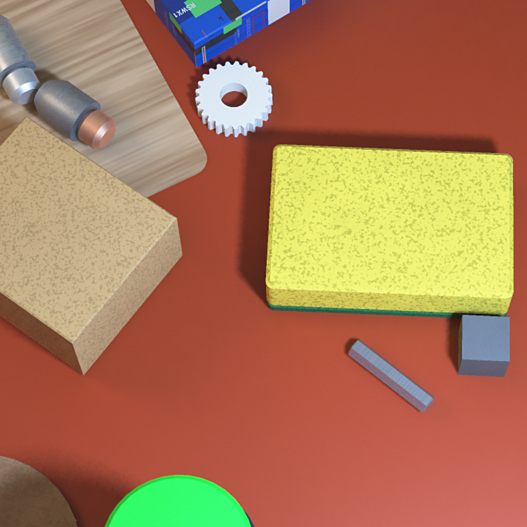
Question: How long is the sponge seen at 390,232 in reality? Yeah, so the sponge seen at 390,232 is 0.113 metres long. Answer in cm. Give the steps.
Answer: Actual span ≈ 11.3 cm (as stated)
So the length is 11.3 cm.
